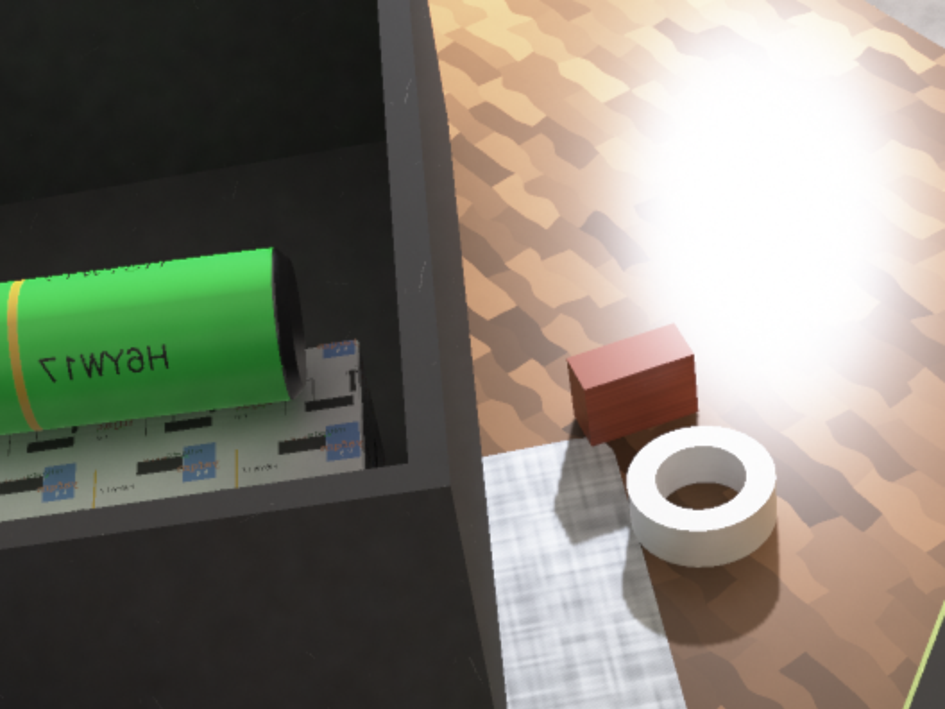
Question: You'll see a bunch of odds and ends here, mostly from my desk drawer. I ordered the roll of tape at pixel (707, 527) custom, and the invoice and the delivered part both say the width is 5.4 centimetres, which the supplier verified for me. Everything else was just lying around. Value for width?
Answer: 5.4 centimetres

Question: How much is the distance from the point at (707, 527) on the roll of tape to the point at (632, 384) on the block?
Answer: 7.8 centimetres

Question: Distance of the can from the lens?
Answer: 77.5 centimetres

